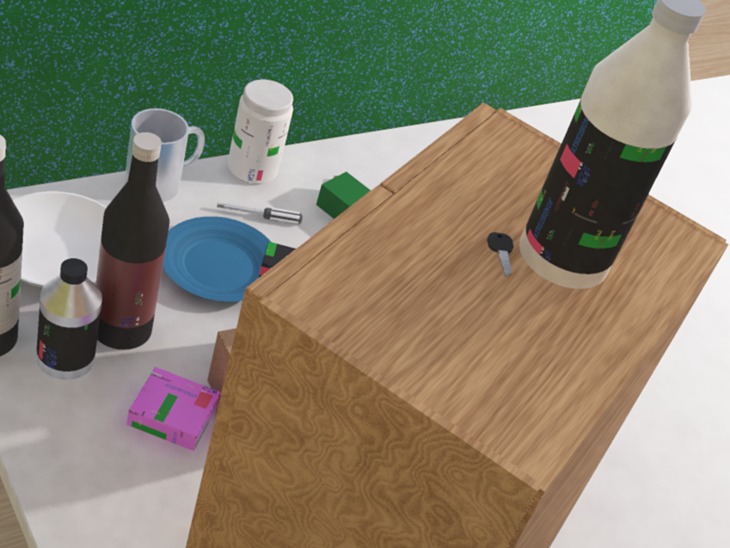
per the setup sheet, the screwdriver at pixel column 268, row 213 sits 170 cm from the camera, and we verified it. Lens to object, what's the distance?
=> Relative to the camera, the screwdriver at pixel column 268, row 213 sits at a depth of 170 cm.
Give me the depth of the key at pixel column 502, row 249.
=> The distance from the camera to the key at pixel column 502, row 249 is 86.9 cm.
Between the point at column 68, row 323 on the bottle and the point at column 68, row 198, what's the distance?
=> Measured in 3D, the distance from the point at column 68, row 323 on the bottle to the point at column 68, row 198 is 29.5 cm.
